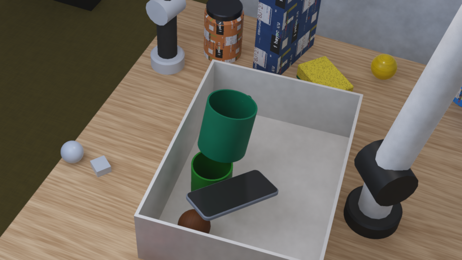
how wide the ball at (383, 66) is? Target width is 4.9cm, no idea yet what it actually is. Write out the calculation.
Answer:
Distance ≈ 144.0 cm
Edge pixels: (374, 76), (393, 57)
Apparent span = √((393 - 374)² + (76 - 57)²) = 27 px
Focal length ≈ 670 px
Real span = distance · apparent span / focal length = 144.0 · 27 / 670 = 5.8 cm
